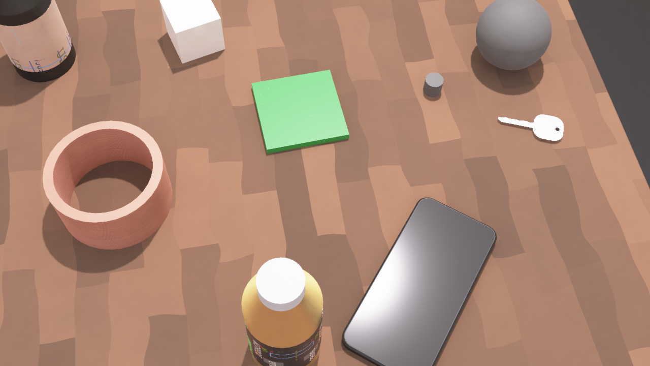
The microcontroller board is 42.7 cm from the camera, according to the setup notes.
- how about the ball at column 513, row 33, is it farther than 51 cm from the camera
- yes
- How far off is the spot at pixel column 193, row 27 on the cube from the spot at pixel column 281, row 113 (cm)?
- 10.8 cm
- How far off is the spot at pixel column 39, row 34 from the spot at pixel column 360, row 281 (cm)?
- 33.9 cm
